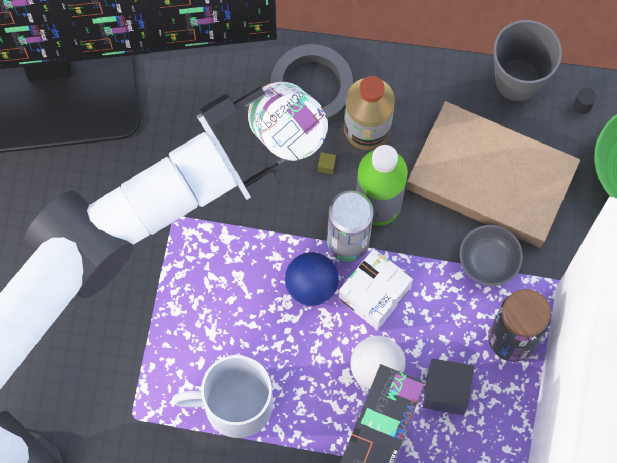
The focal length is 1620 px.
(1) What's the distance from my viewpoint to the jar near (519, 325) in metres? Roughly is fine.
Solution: 1.9 m
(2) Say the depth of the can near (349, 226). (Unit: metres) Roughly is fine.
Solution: 1.9 m
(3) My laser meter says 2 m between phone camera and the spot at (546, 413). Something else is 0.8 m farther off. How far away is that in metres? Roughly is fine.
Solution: 2.8 m
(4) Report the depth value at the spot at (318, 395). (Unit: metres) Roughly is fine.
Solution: 2.1 m
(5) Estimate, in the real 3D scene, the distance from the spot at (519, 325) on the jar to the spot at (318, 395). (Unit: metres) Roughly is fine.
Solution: 0.3 m
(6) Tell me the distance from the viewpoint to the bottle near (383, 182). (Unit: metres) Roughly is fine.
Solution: 2.1 m
